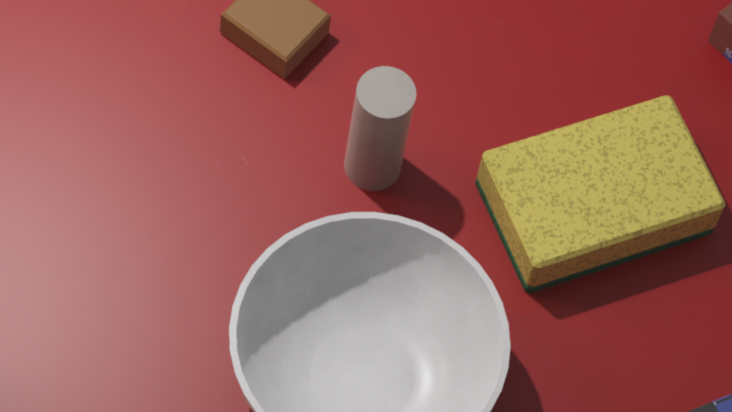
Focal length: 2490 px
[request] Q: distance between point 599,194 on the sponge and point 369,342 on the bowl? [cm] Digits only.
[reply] 12.6
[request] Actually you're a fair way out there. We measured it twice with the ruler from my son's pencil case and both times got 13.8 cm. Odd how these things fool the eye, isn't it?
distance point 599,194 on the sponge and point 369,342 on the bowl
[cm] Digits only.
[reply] 13.8
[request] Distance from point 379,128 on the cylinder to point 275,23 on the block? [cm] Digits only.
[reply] 10.8
